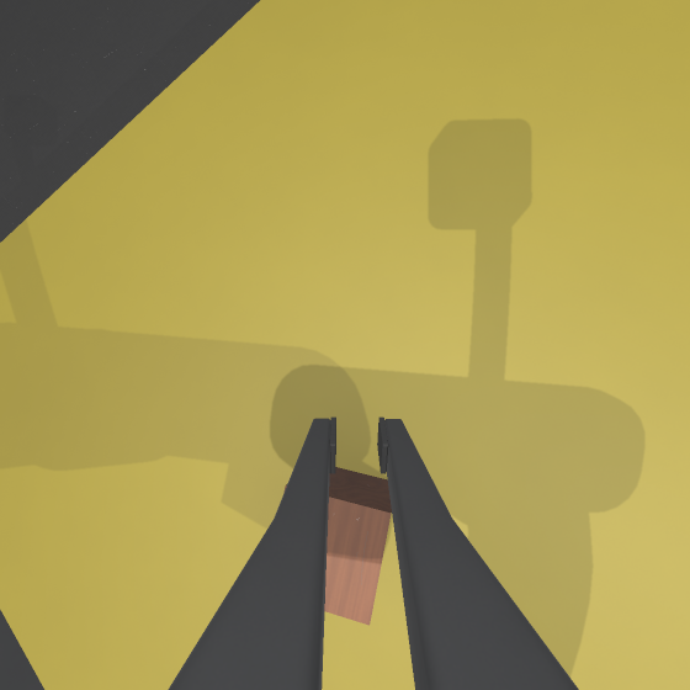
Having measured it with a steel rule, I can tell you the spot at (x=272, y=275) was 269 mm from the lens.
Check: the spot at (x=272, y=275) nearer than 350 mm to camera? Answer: Yes
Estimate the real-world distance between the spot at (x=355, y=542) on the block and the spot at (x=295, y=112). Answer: Straight line: 268 mm.
